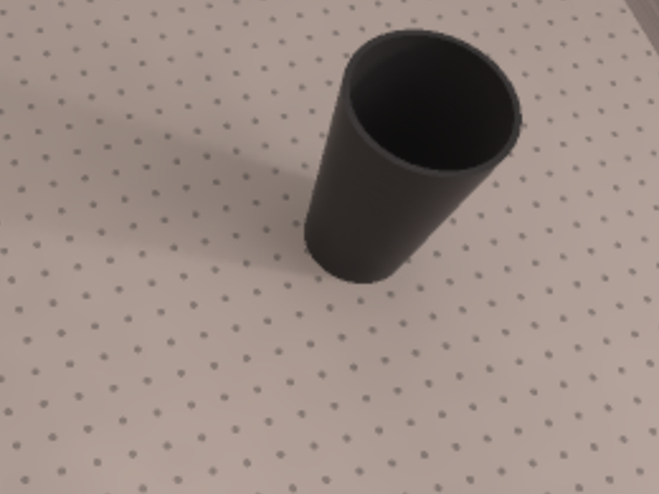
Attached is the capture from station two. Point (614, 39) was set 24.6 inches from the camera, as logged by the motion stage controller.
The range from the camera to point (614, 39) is 24.6 inches.
